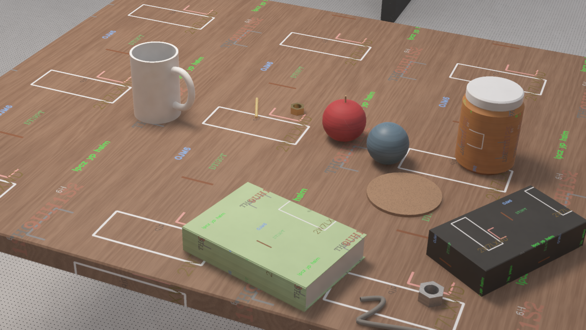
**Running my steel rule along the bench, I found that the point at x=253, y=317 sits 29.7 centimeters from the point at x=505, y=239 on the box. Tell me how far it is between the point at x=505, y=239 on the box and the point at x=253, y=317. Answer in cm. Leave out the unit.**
29.7

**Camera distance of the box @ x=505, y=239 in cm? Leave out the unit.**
104.6

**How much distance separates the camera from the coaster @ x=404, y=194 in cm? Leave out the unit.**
117.7

